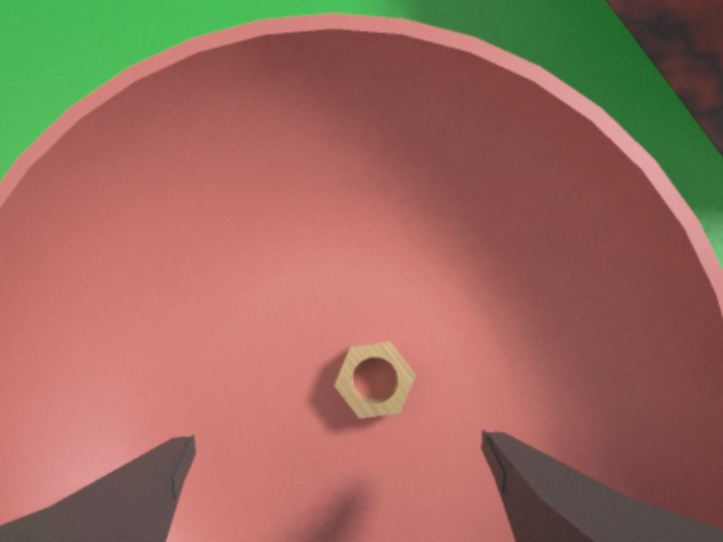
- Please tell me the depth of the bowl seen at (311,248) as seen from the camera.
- 148 millimeters
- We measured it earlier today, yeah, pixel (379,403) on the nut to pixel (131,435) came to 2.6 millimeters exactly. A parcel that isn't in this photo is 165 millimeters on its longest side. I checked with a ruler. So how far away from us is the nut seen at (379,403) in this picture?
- 136 millimeters
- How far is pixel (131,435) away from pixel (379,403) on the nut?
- I think there's been a mix-up: it looks like 59 millimeters, not 2.6 millimeters.
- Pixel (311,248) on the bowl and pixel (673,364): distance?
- 82 millimeters
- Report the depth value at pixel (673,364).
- 125 millimeters
